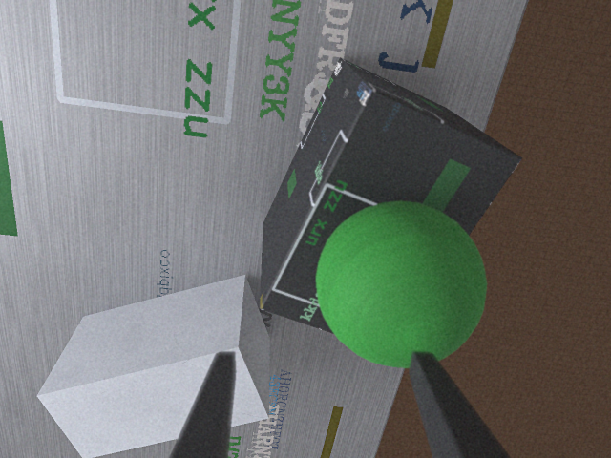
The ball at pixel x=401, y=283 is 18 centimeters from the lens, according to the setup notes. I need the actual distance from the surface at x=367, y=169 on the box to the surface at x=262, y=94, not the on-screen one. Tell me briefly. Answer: I get 12.7 centimeters.
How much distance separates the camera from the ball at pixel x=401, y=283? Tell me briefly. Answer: From what you told me, 18 centimeters.
